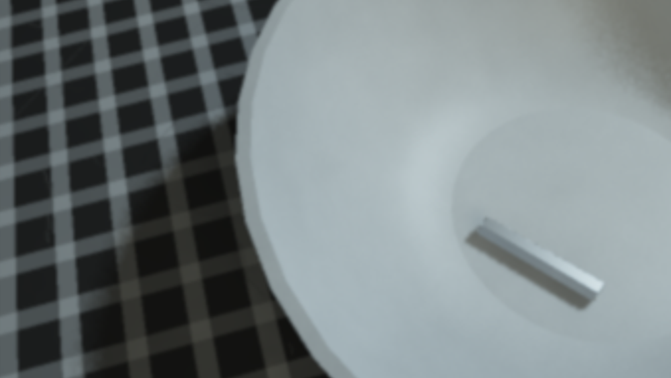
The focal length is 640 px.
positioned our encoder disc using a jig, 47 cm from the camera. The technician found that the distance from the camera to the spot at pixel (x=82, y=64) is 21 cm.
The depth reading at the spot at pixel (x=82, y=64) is 21 cm.
